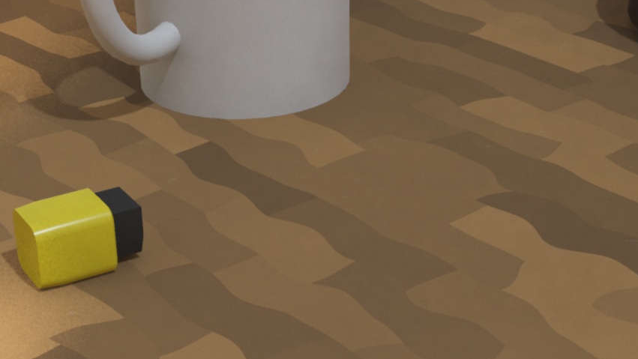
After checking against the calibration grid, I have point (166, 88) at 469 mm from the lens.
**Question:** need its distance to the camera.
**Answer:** 469 mm

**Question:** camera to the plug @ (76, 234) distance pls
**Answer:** approximately 358 mm

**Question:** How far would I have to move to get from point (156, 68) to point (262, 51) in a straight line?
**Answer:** approximately 40 mm

